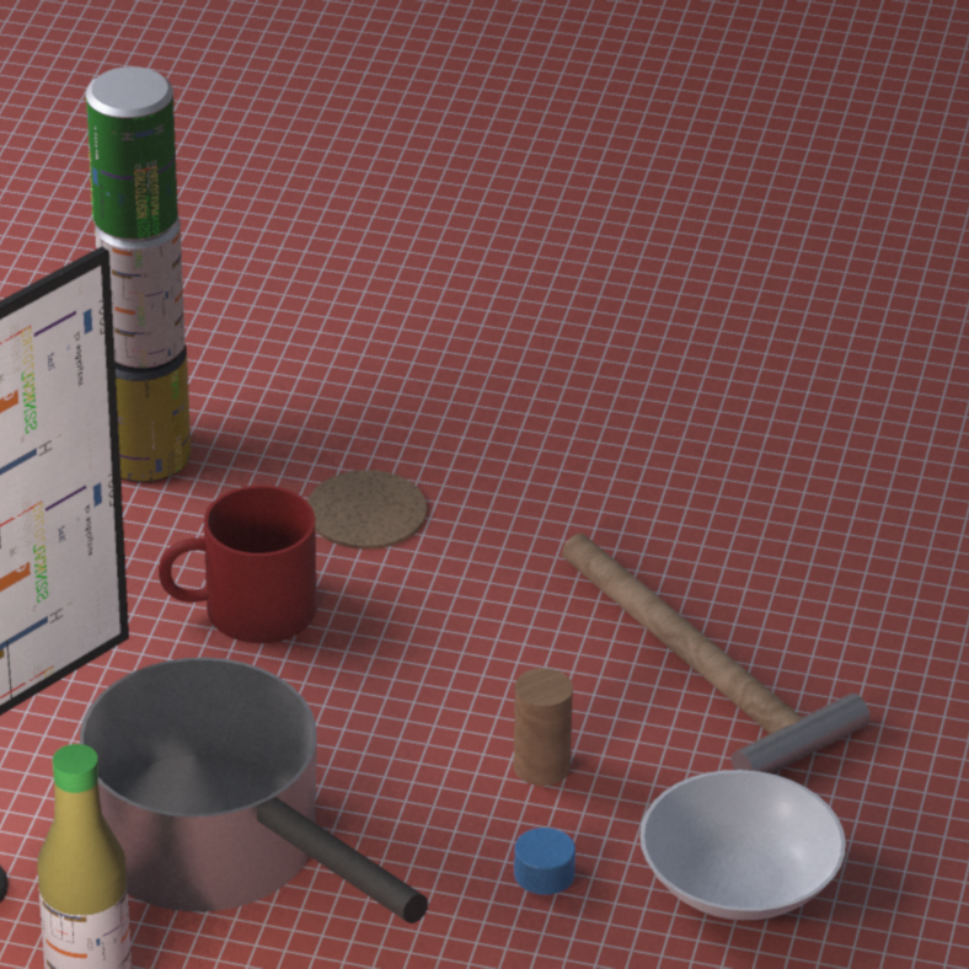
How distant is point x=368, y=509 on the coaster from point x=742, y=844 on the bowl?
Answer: 47 centimetres
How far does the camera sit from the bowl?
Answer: 320 centimetres
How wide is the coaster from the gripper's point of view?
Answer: 9 centimetres
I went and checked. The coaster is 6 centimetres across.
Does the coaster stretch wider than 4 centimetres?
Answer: Yep
